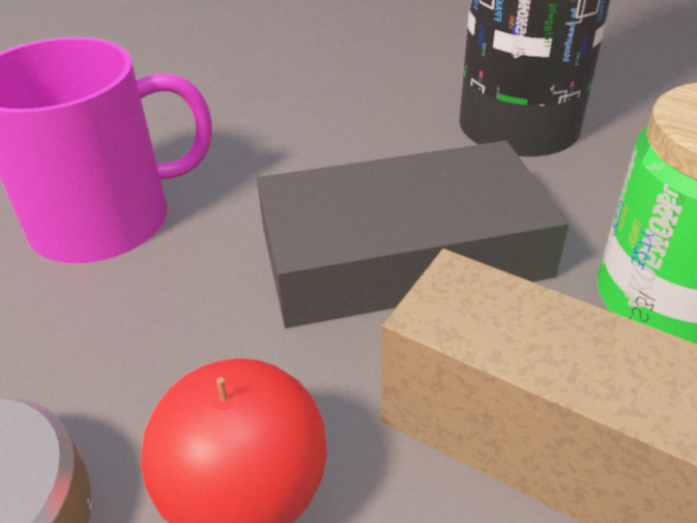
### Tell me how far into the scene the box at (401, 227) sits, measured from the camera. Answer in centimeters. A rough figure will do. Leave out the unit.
35

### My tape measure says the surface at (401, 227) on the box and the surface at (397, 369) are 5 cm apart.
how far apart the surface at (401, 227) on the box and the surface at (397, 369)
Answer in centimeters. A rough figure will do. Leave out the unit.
5

